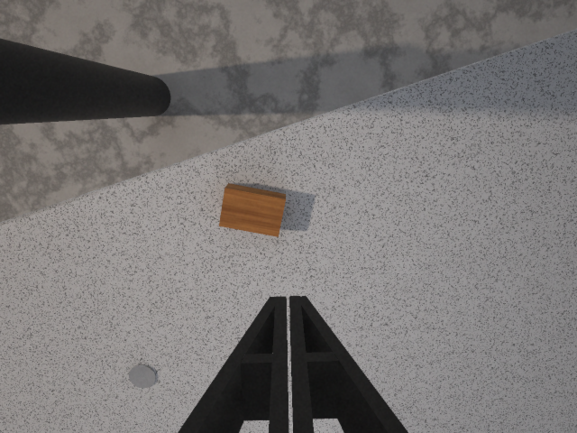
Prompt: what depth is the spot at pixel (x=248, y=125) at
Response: ~930 millimeters.

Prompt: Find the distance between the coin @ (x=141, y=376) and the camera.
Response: ~378 millimeters.

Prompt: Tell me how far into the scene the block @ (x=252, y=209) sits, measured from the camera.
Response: ~316 millimeters.

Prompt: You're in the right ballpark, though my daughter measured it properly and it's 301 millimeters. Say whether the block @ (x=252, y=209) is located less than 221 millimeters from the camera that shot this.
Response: No.

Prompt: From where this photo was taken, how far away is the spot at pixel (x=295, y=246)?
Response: ~330 millimeters.

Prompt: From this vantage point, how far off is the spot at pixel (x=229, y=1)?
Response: ~819 millimeters.

